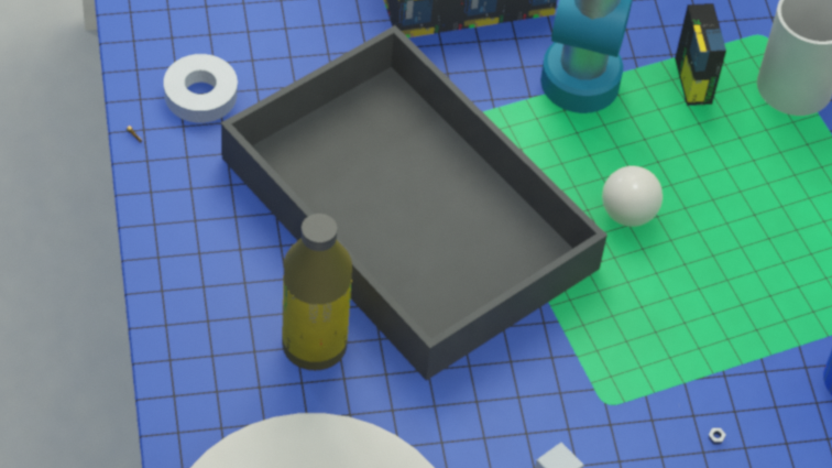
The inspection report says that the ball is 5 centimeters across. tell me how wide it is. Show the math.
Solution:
True size ≈ 5.0 cm (given)
Answer: 5.0 cm
